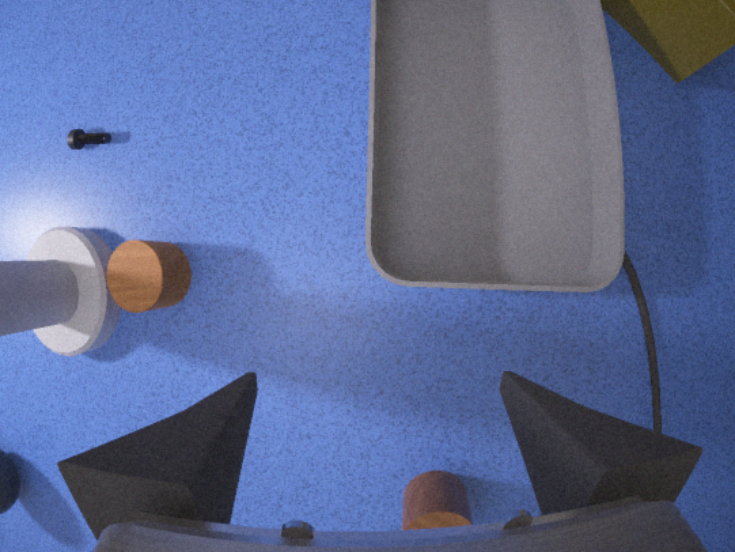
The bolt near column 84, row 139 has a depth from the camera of 24cm.
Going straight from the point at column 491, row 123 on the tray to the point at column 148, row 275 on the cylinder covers 20.9cm.
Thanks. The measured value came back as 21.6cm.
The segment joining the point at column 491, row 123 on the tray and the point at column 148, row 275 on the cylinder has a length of 21.6cm.
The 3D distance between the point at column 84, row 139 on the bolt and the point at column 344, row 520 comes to 32cm.
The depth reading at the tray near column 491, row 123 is 23.2cm.
